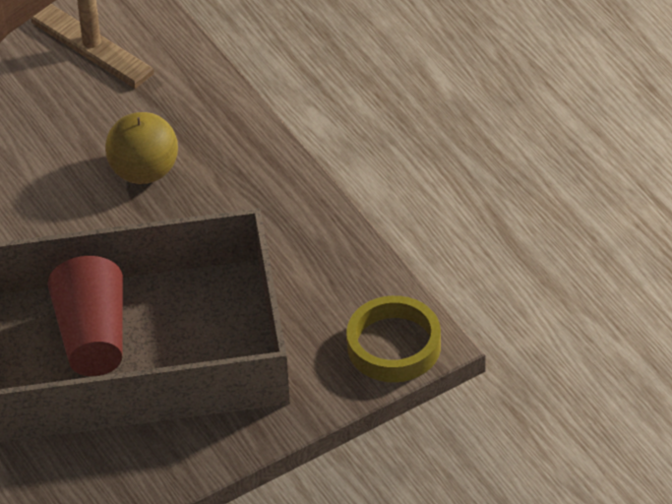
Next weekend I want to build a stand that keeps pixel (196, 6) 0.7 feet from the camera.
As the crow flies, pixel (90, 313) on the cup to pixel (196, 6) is 4.6 feet.
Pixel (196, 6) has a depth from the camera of 15.7 feet.
